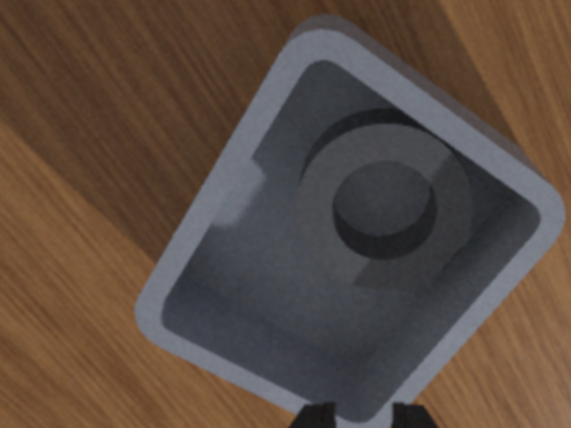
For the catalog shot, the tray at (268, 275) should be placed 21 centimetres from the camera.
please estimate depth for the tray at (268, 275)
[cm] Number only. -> 22.3
